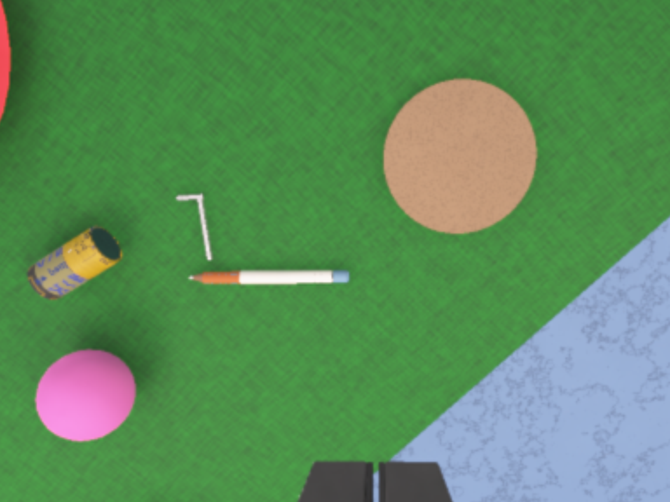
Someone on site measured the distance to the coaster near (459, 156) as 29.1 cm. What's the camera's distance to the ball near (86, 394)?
29.9 cm
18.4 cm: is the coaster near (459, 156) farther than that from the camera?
yes
